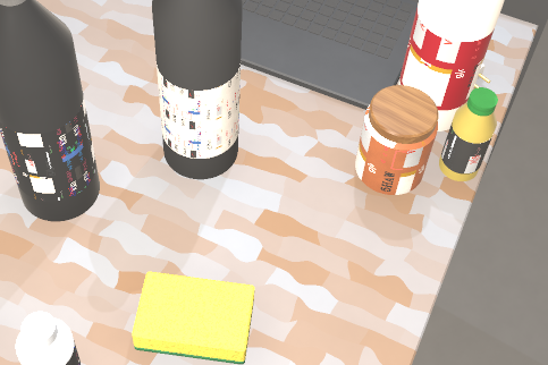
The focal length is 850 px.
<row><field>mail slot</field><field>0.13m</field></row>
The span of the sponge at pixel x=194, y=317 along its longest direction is 0.11m.
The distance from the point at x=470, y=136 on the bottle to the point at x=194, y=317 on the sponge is 0.36m.
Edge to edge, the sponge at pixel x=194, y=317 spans 0.08m.
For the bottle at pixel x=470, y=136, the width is 0.04m.
